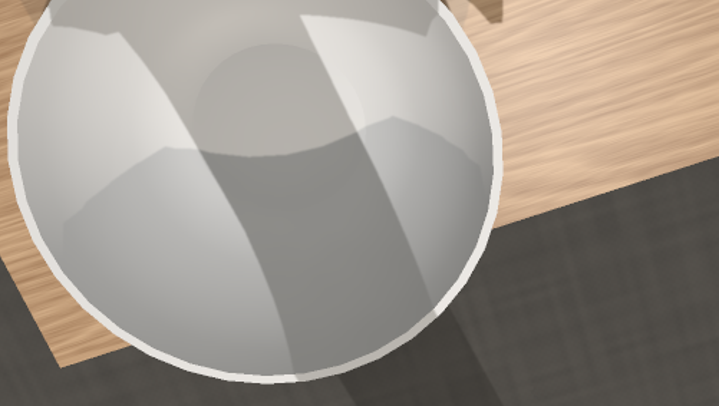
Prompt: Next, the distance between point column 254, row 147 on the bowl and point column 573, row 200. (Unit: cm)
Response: 12 centimeters

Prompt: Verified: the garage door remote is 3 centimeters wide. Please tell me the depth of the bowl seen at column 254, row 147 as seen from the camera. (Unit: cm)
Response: 34.4 centimeters

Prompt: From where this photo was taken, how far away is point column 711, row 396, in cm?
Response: 37.2 centimeters

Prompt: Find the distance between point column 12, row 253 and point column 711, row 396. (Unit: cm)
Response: 28.1 centimeters

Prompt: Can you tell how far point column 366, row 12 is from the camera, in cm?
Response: 31.3 centimeters

